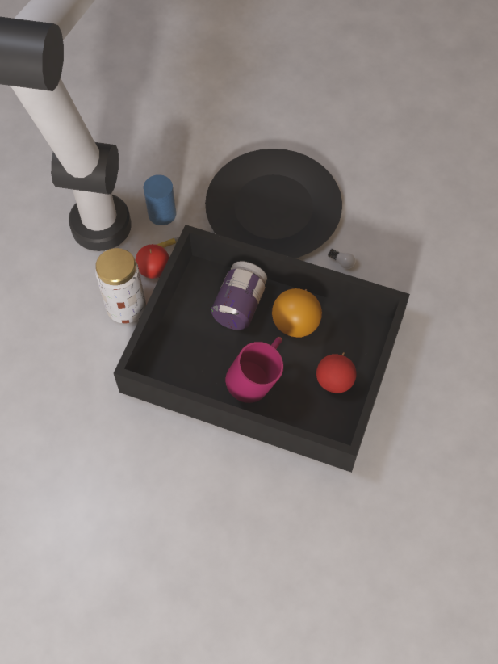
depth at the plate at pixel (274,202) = 169.2 cm.
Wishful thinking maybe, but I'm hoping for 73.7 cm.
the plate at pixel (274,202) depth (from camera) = 169.2 cm.
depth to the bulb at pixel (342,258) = 160.9 cm.
